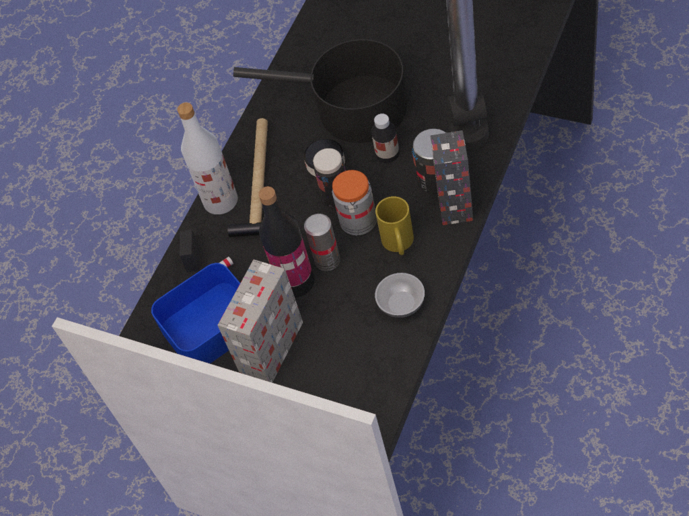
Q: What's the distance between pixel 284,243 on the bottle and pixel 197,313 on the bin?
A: 0.28 meters
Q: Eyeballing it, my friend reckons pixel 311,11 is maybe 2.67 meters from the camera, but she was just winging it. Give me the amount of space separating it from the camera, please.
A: 2.8 meters
